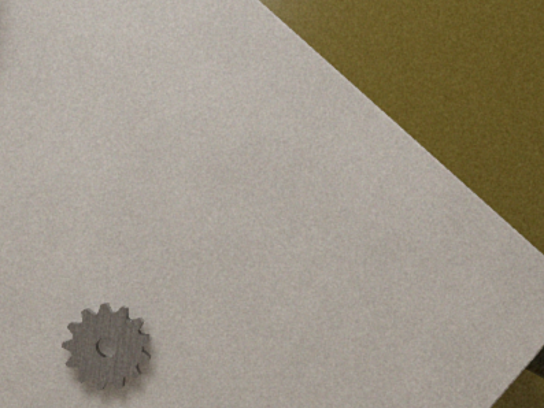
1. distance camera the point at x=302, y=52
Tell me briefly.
Estimated at 44.1 centimetres.
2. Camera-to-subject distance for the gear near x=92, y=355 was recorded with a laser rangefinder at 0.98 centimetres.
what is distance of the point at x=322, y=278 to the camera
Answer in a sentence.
I'd say 43.3 centimetres.
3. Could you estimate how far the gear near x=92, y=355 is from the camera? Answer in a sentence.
It looks closer to 42.3 centimetres, so I'd double-check that 0.98 centimetres.
